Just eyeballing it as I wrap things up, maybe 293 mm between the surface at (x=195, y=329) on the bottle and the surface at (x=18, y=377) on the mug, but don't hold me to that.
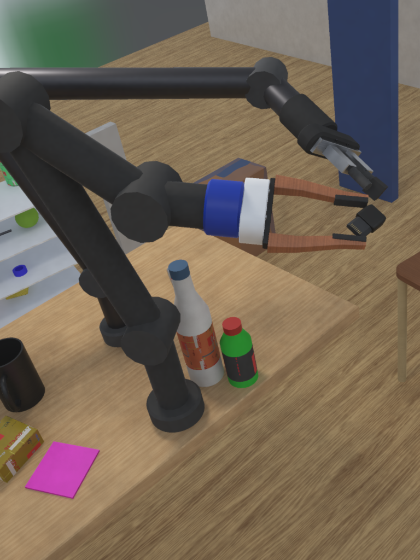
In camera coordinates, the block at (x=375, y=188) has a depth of 833 mm.
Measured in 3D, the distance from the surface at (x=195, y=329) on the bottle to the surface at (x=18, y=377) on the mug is 317 mm.
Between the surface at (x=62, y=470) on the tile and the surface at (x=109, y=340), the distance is 271 mm.
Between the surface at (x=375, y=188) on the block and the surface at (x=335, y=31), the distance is 2050 mm.
